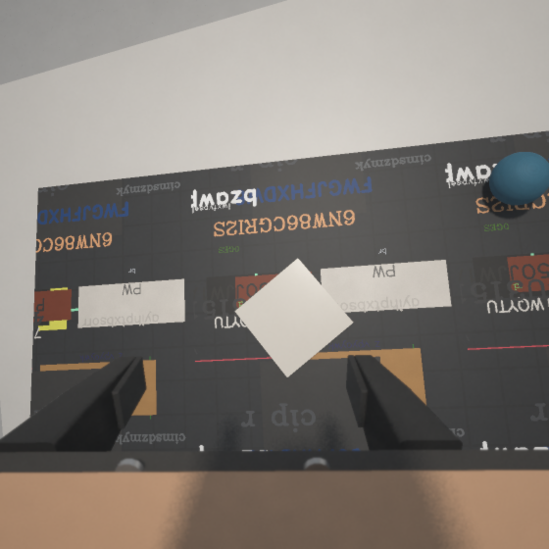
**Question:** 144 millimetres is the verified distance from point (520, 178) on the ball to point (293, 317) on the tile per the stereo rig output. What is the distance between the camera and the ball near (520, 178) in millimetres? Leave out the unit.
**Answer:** 190

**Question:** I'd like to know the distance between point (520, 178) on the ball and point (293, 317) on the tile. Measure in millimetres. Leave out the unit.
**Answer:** 144

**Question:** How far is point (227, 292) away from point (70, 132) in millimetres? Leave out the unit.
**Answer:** 170

